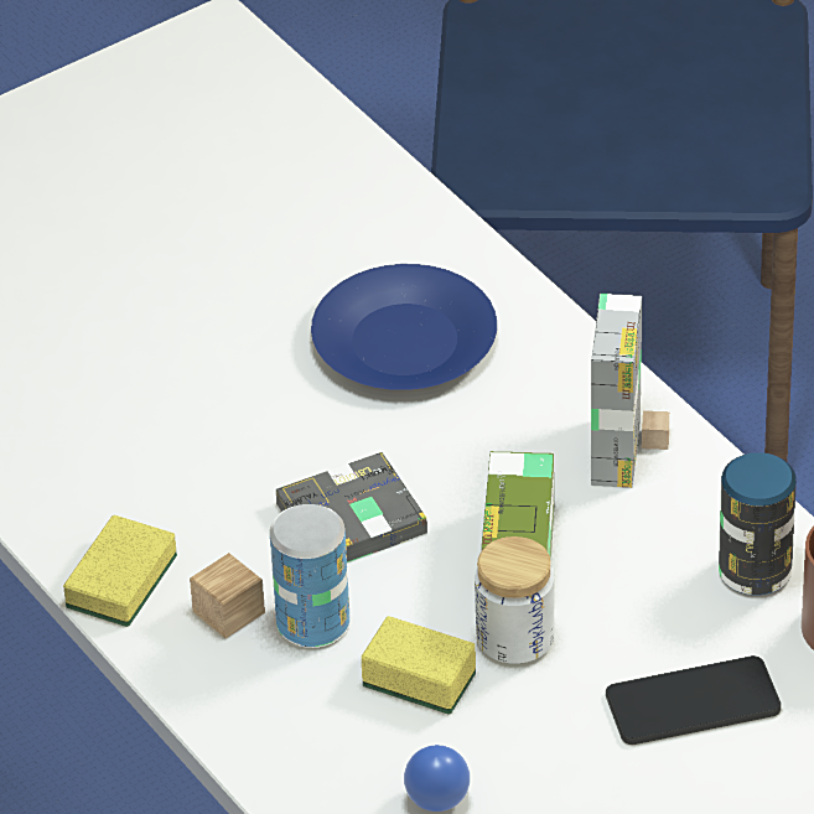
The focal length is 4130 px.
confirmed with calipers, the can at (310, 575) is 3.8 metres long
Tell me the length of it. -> I think there's been a mix-up: it looks like 0.13 metres, not 3.8 metres.
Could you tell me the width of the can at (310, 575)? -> 0.06 metres
